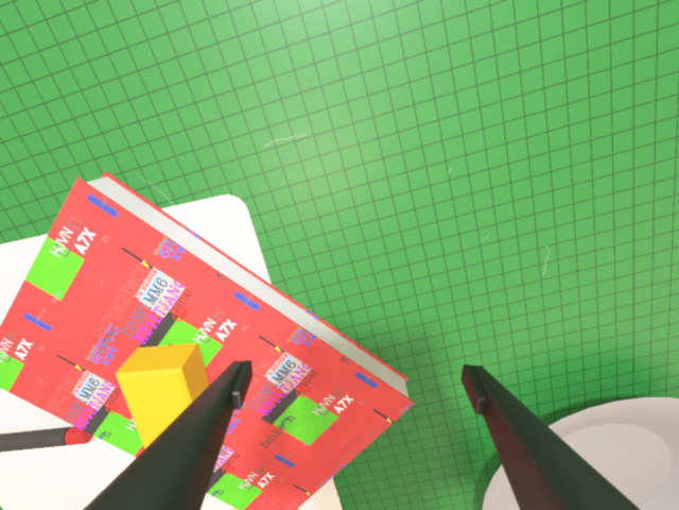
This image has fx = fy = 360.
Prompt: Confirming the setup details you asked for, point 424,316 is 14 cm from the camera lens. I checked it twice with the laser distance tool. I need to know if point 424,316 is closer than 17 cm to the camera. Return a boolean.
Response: True

